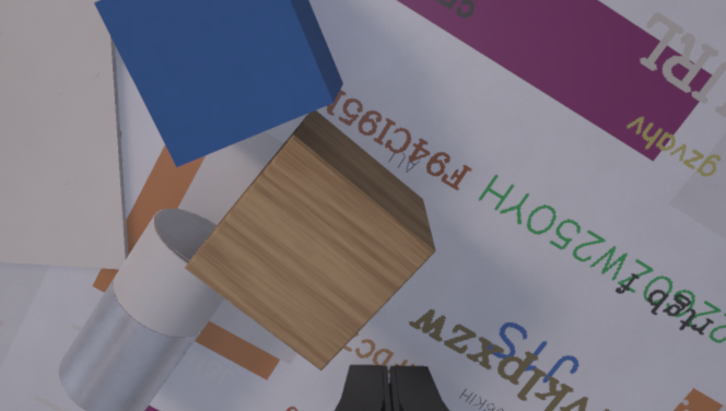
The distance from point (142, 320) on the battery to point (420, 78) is 3.5 in.
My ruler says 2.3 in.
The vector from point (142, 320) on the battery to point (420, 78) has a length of 2.3 in.
